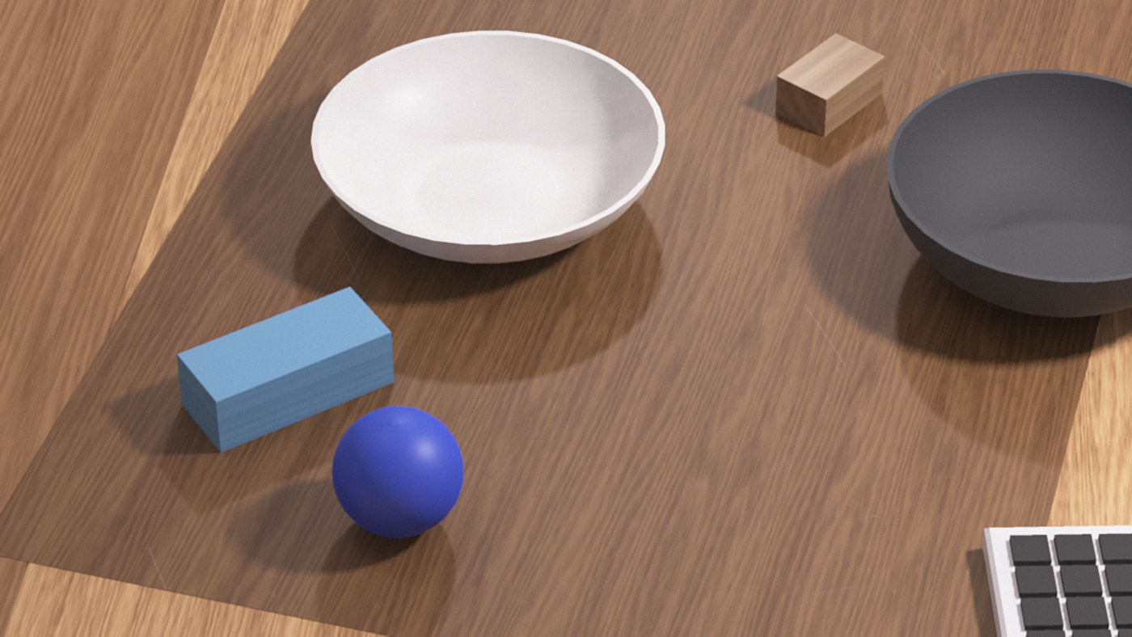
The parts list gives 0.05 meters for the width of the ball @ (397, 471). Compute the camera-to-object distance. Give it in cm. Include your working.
True size ≈ 5.0 cm (your figure)
Opposite edges: (331, 471), (462, 471)
Apparent size = 462 − 331 = 131 px
Focal length ≈ 3320 px
Distance = focal length × true size ÷ apparent size = 3320 × 5.0 ÷ 131 = 126.7 cm
